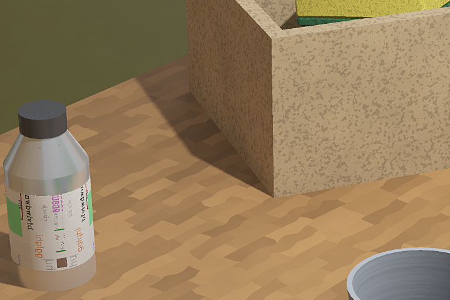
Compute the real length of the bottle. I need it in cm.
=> 12.2 centimeters
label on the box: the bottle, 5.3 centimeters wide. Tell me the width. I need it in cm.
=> 5.3 centimeters
